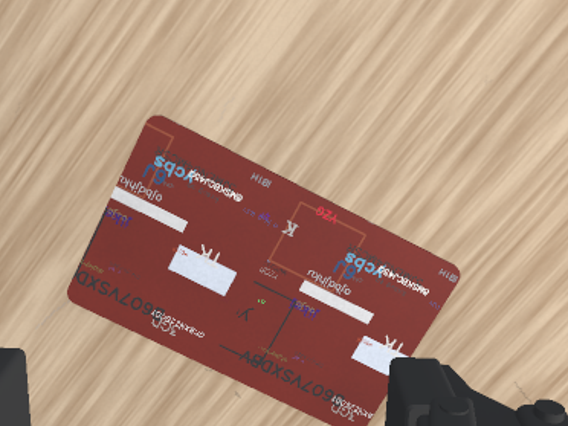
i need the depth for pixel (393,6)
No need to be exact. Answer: about 16 centimeters
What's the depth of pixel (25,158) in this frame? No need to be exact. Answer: about 17 centimeters
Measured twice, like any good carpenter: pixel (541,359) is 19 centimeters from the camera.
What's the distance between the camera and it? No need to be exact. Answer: 19 centimeters
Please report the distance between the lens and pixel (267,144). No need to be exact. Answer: about 17 centimeters
